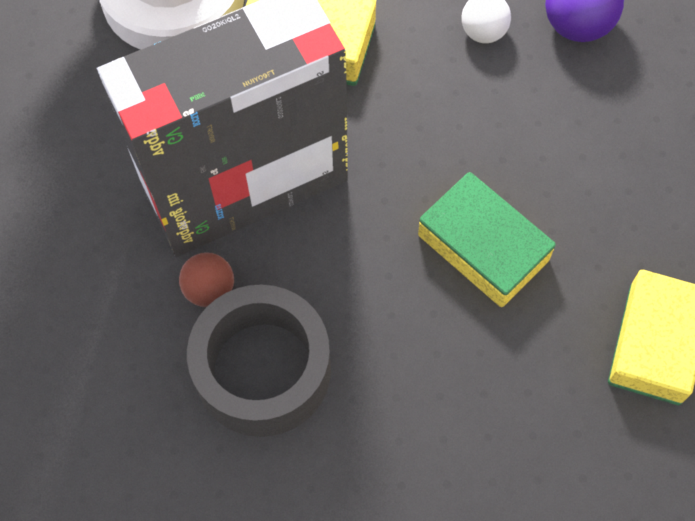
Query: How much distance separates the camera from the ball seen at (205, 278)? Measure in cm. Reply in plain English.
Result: The camera is 84.4cm from the ball seen at (205, 278).
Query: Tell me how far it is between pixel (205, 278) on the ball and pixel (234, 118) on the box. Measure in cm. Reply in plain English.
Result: 14.6cm
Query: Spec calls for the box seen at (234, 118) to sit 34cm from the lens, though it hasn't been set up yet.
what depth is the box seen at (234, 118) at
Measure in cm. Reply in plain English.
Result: Roughly 75.4cm.
